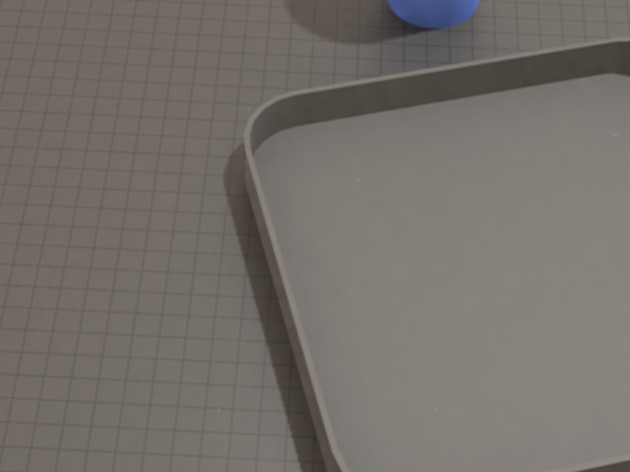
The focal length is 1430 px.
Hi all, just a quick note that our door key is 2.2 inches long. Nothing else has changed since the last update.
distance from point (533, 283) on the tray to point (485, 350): 1.6 inches
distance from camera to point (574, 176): 25.9 inches
